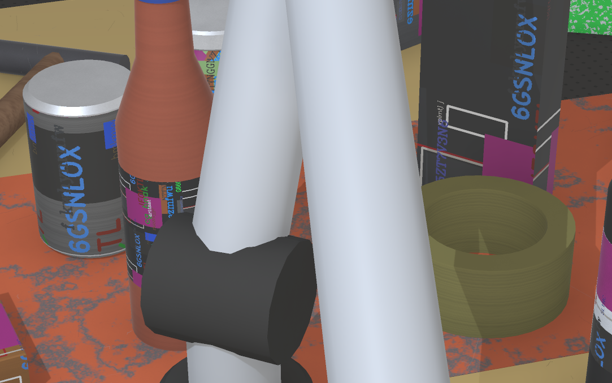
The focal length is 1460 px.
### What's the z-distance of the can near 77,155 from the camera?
897 mm

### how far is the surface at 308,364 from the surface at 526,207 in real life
176 mm

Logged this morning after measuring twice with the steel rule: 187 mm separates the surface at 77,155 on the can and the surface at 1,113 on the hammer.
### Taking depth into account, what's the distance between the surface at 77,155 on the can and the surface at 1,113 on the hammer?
187 mm

